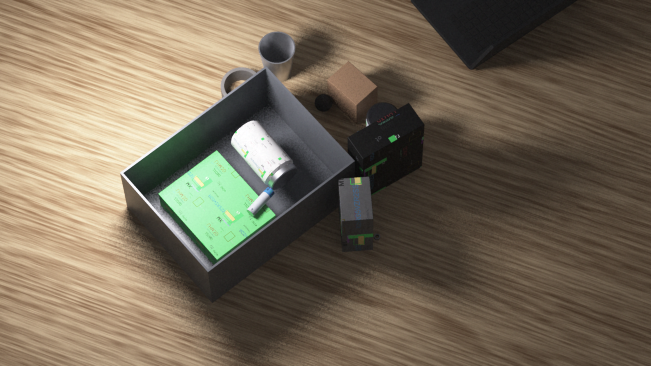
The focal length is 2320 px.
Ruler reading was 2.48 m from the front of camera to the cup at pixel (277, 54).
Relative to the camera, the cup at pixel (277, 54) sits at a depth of 2.48 m.
